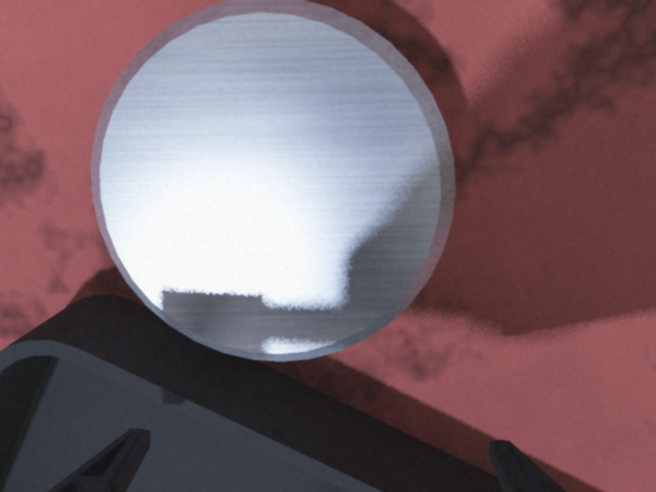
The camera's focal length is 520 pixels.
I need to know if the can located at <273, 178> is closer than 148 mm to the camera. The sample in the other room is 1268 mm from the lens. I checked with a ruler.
Yes
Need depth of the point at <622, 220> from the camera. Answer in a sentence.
The distance from the camera to the point at <622, 220> is 150 mm.
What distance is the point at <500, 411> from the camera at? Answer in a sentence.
The z-distance from the camera to the point at <500, 411> is 167 mm.
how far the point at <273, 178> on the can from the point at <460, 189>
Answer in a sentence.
In the real scene, the point at <273, 178> on the can and the point at <460, 189> are separated by 61 mm, point to point.
